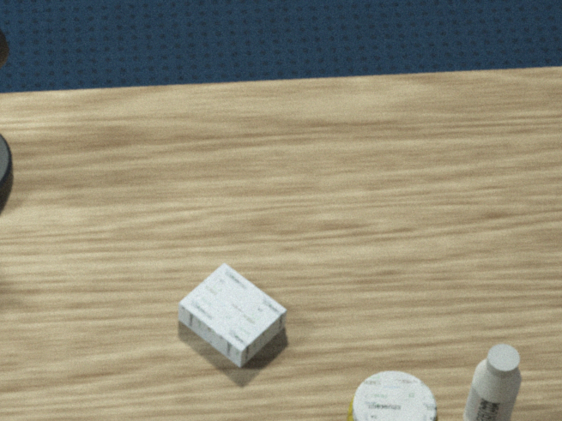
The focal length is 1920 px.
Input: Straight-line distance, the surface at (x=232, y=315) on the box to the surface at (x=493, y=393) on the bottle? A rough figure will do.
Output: 28 cm
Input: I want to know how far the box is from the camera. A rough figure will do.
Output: 193 cm
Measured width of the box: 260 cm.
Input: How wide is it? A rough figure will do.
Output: That 260 cm doesn't fit this picture. I'd estimate 9 cm.
